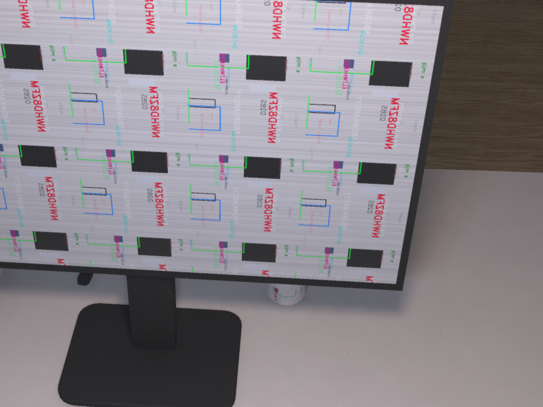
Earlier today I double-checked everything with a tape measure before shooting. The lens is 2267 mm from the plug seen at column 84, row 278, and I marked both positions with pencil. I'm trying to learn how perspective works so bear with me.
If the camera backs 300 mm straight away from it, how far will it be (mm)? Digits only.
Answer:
2567
